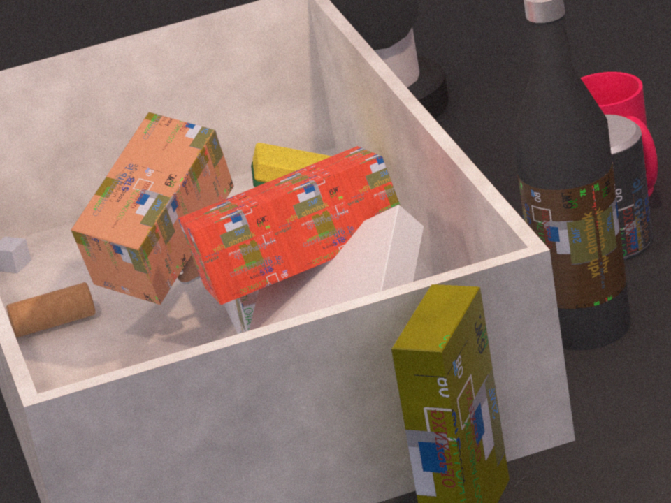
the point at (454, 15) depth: 8.3 ft.
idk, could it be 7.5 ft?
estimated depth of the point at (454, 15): 8.3 ft.
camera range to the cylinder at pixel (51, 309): 6.7 ft.
